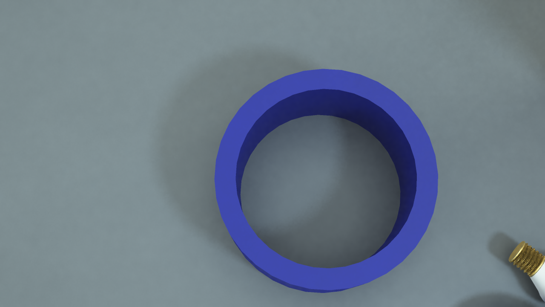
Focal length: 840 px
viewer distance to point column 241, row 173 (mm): 391
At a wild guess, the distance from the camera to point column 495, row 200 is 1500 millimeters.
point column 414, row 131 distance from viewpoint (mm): 356
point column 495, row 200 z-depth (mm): 399
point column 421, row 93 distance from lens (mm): 409
